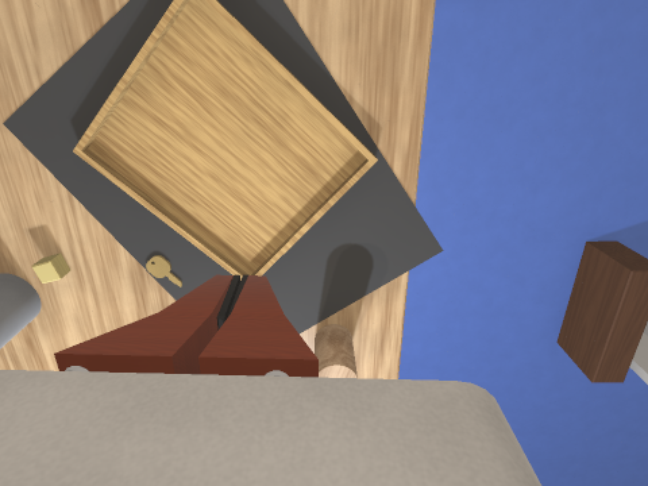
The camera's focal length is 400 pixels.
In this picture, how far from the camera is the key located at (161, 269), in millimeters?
About 426 millimeters.

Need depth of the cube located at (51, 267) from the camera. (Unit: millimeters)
It's about 403 millimeters away.

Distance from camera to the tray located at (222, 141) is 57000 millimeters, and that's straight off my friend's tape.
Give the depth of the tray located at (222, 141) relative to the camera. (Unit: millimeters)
That 57000 millimeters doesn't fit this picture. I'd estimate 373 millimeters.

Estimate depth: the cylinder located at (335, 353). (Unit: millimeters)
418 millimeters or so.

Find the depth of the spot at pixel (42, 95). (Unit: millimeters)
It's about 355 millimeters away.

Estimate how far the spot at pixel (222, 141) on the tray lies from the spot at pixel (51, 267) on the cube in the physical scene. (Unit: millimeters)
approx 225 millimeters

